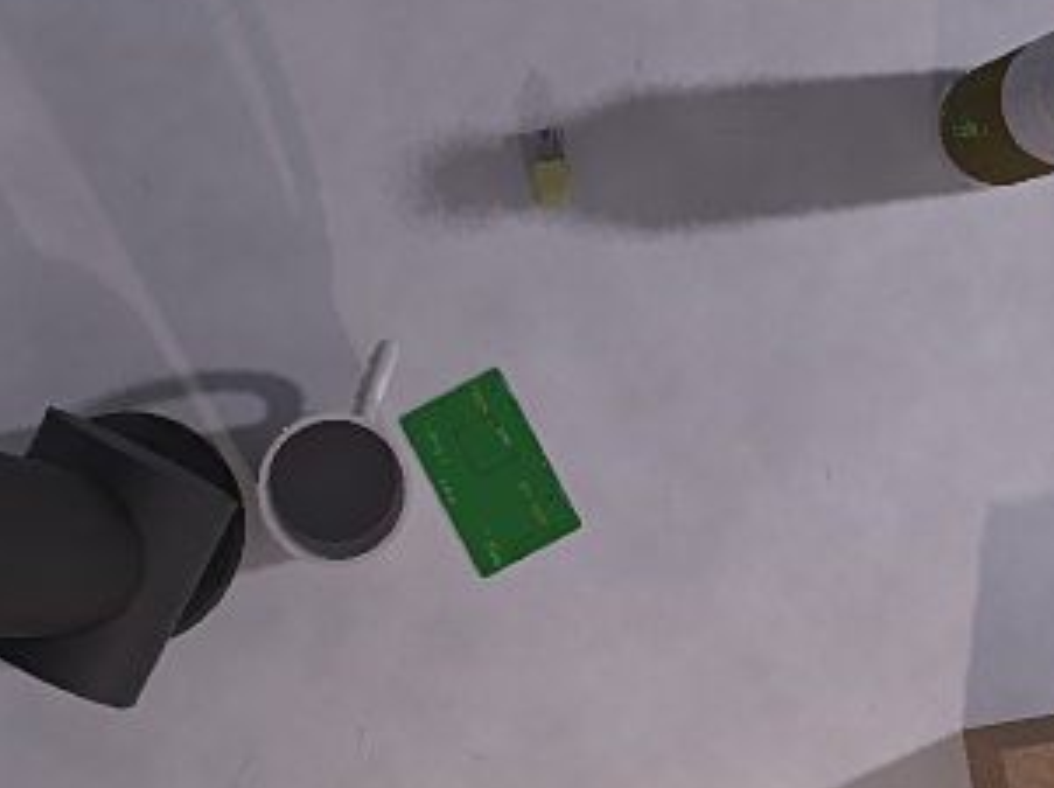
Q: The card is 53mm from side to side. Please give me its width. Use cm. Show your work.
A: Actual size = 5.3 cm (given)
There's nothing to calculate: the width is 5.3 cm.
